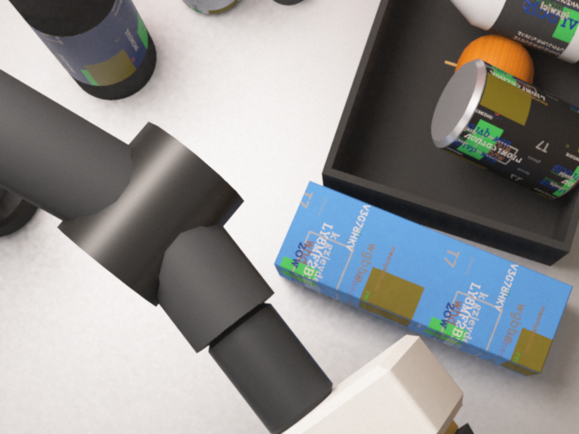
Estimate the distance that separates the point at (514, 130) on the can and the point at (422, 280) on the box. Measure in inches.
5.3

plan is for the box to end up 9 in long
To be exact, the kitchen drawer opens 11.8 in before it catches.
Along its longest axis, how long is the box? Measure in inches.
8.6

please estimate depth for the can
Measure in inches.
29.4

